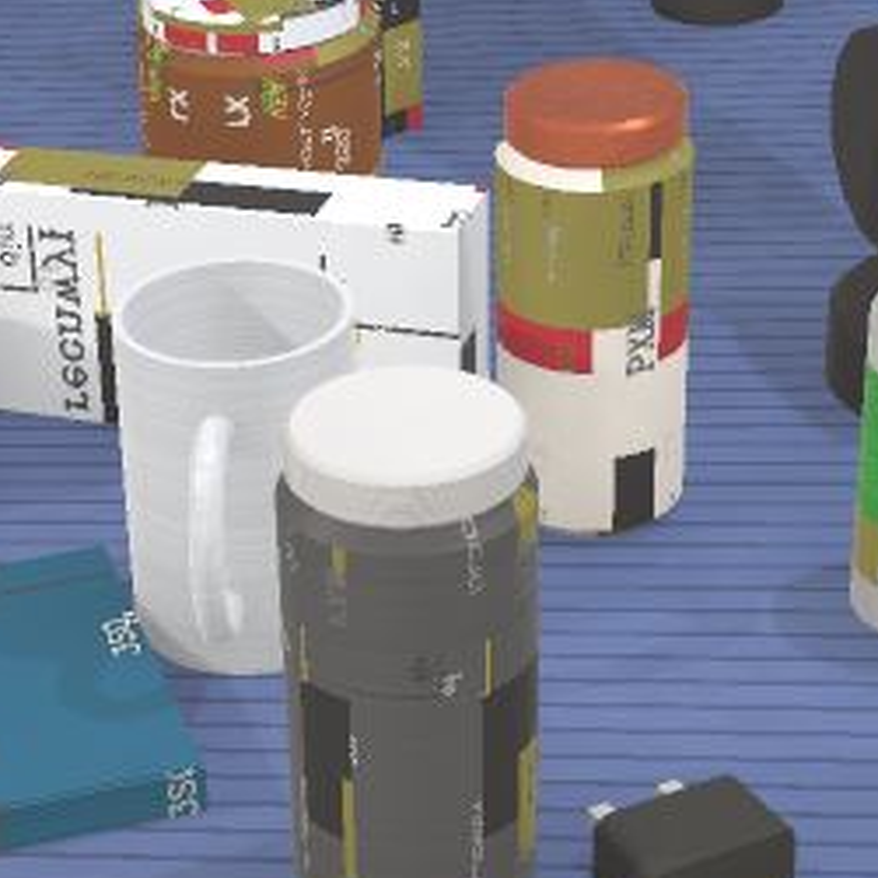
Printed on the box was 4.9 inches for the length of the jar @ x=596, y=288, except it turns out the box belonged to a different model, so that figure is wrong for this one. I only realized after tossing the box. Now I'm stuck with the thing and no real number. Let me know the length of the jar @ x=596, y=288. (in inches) About 6 inches
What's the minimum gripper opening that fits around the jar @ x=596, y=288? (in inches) About 2.3 inches
